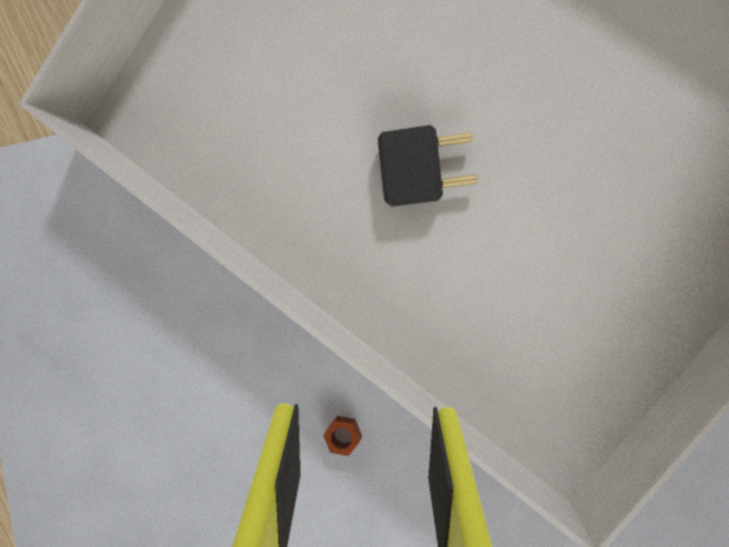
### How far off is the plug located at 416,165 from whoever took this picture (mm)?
223 millimeters

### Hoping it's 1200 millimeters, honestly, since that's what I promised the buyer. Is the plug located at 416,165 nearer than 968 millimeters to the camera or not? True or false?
true

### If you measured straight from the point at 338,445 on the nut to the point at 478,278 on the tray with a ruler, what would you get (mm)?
106 millimeters

